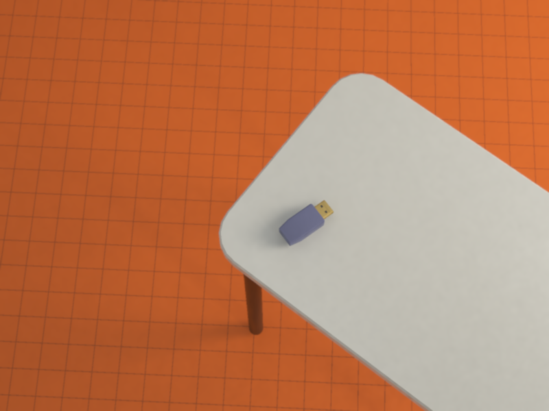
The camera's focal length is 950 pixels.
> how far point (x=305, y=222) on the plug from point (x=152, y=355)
roughly 9.5 inches
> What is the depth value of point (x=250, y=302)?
roughly 22.8 inches
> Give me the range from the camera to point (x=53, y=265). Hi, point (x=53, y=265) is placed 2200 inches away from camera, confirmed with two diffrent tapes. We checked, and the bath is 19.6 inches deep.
It looks closer to 27.1 inches, so I'd double-check that 2200 inches.
